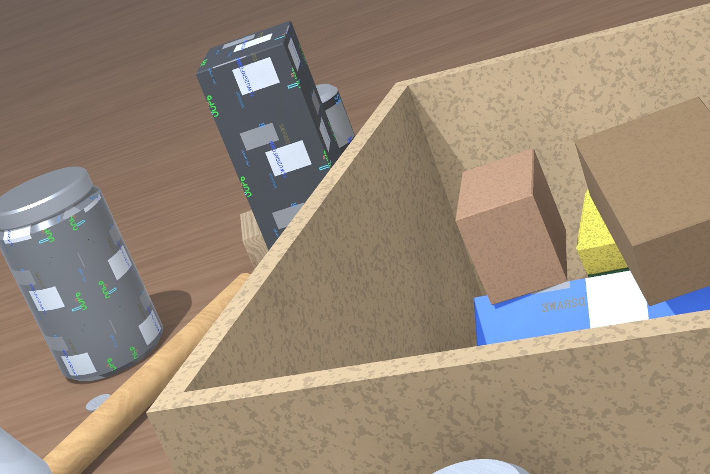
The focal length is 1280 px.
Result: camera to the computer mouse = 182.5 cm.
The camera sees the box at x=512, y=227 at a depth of 73.5 cm.
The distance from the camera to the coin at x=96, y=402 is 96.8 cm.
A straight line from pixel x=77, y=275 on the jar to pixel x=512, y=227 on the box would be 38.6 cm long.
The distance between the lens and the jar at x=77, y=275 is 97.4 cm.
